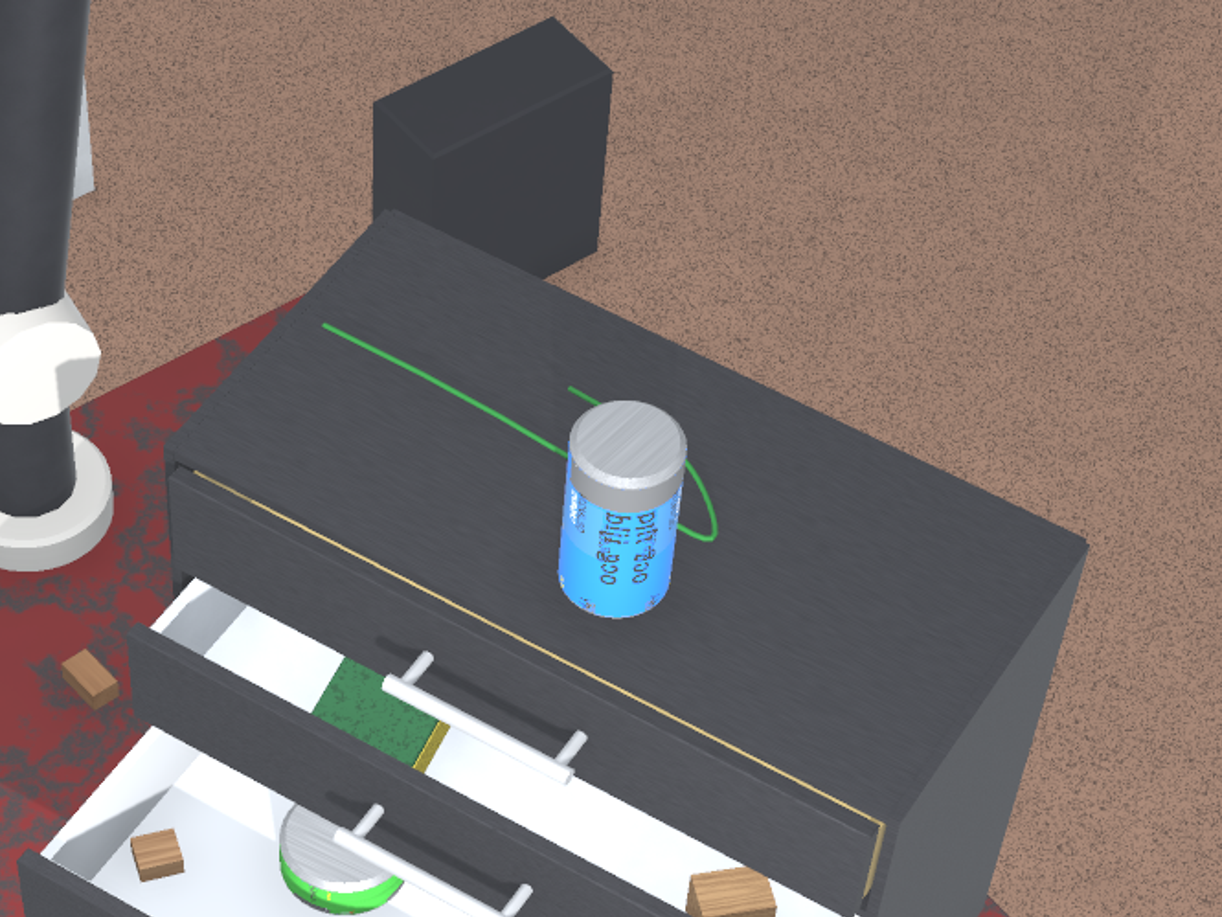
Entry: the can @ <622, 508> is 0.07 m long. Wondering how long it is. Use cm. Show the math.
Actual size = 7.0 cm (as stated)
No estimate is needed, so the answer is 7.0 cm.
